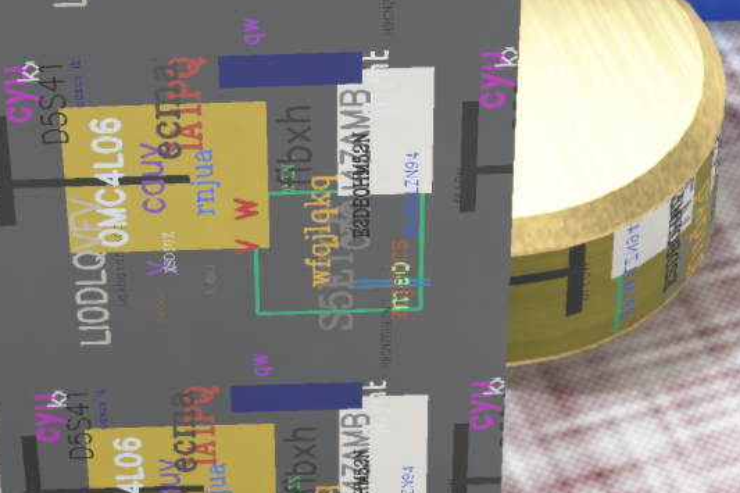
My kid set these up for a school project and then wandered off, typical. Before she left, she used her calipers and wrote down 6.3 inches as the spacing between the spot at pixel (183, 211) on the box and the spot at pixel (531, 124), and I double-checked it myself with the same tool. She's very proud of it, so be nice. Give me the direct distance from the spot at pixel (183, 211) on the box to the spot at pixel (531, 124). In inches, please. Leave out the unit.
6.3

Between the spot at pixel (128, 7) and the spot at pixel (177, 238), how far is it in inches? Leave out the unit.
2

